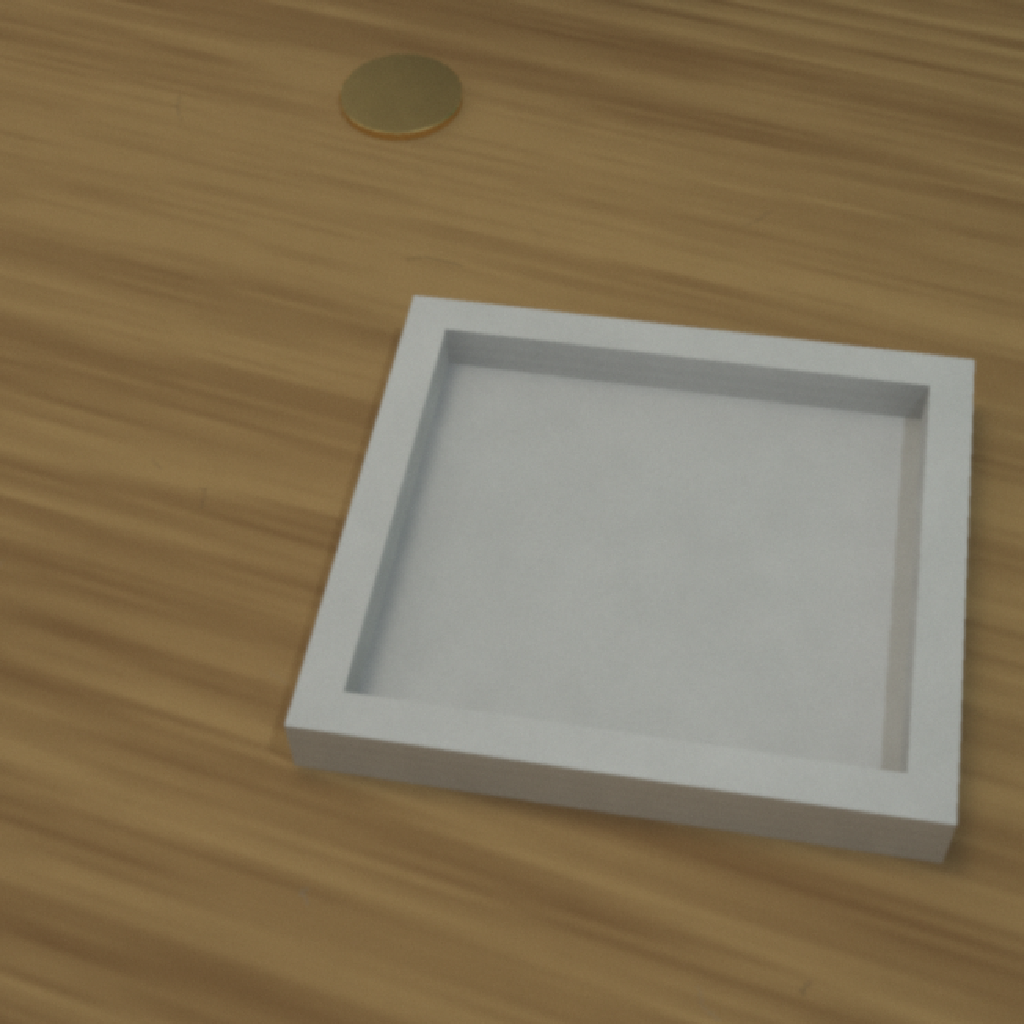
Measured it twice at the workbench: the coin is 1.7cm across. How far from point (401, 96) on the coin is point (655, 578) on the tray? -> 8.9cm
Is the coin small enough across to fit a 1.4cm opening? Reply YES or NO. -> NO
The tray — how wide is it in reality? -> 6.6cm
